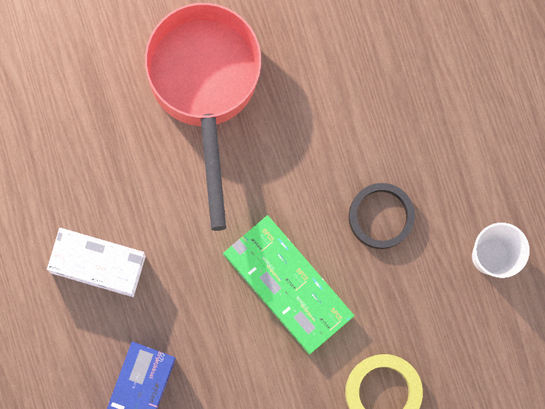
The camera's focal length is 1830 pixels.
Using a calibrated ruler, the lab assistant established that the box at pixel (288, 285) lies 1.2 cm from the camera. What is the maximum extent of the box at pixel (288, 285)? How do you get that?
1.2 cm can't be right, so I'll go by the picture.
Distance from the camera: about 271.2 cm
Edge pixels: (245, 234), (331, 335)
Size in the image = sqrt((331 - 245)^2 + (335 - 234)^2) = 133 px
Actual size = distance from the camera * size in the image / focal length = 271.2 * 133 / 1830 = 19.7 cm
